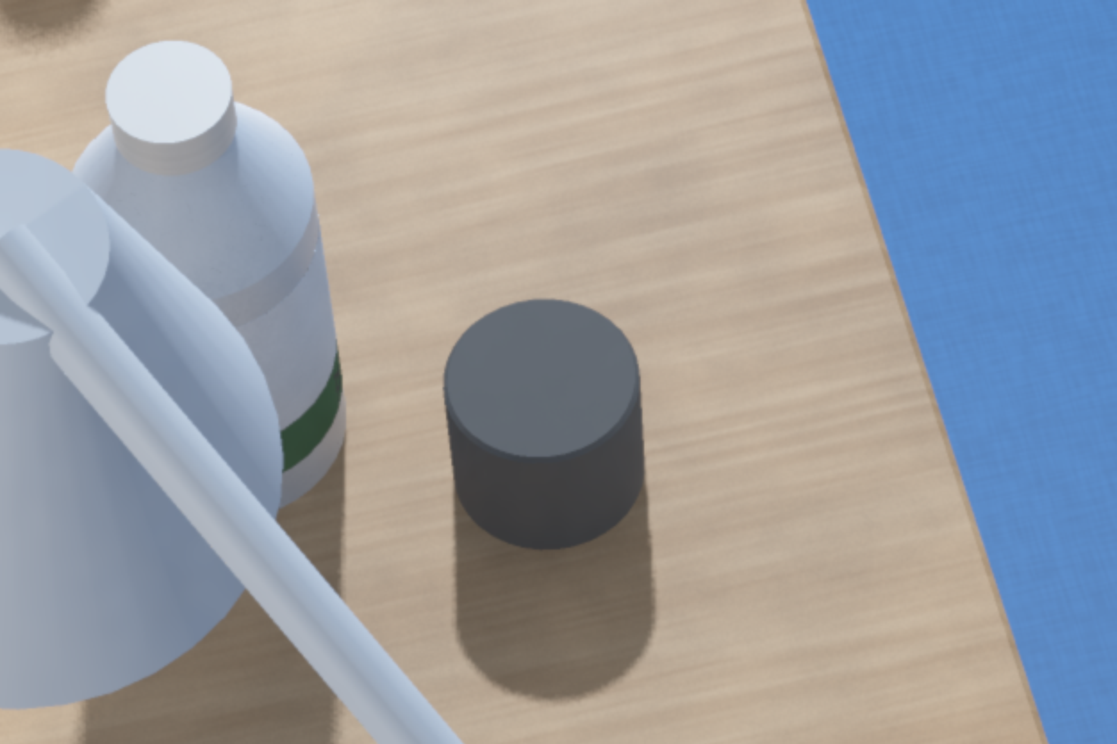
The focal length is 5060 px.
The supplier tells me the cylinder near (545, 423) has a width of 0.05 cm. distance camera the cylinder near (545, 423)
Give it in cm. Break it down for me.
0.05 cm can't be right, so I'll go by the picture.
Real span ≈ 4.8 cm
Edge pixels: (449, 429), (641, 418)
Span in pixels = √((641 - 449)² + (429 - 418)²) = 192 px
Depth = focal length × real span / span in pixels = 5060 × 4.8 / 192 = 126.5 cm
